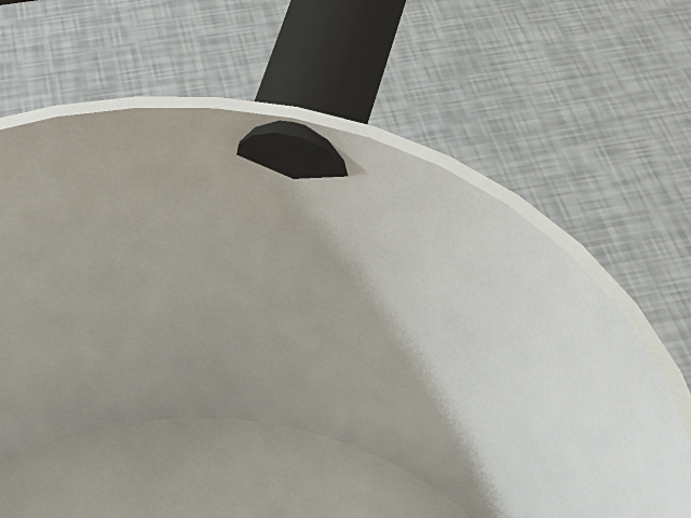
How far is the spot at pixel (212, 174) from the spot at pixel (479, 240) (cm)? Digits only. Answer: 5.3
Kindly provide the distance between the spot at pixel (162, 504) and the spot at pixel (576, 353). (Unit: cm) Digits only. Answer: 10.7
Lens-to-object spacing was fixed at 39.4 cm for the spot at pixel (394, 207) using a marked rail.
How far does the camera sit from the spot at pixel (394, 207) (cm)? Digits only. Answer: 39.4
